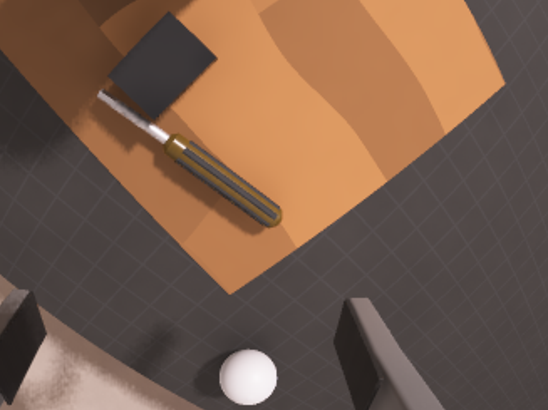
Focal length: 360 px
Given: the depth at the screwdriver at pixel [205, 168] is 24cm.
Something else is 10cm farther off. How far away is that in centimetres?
34cm
